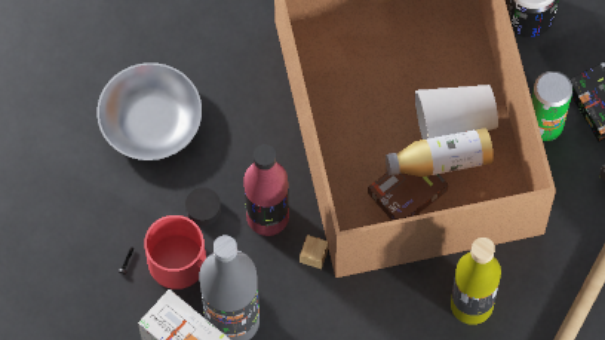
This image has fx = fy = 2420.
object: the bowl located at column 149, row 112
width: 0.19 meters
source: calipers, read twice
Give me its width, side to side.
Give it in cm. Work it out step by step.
Real size ≈ 19.0 cm (from the question)
No estimate is needed, so the answer is 19.0 cm.
